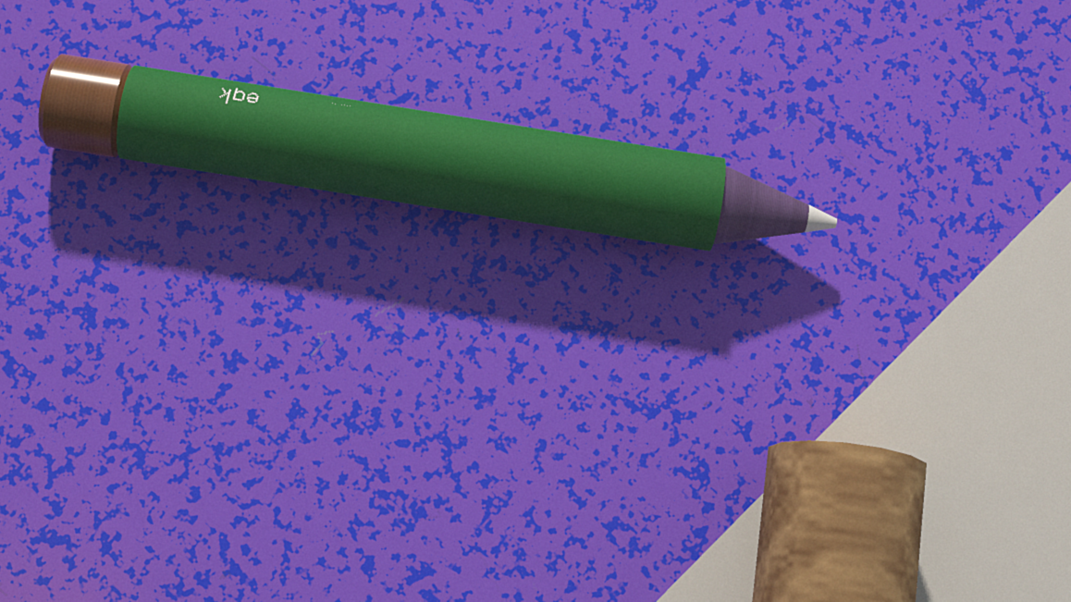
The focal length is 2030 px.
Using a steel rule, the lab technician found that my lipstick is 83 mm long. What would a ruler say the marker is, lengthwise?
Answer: roughly 131 mm
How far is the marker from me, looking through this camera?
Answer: roughly 326 mm
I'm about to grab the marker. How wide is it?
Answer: roughly 15 mm
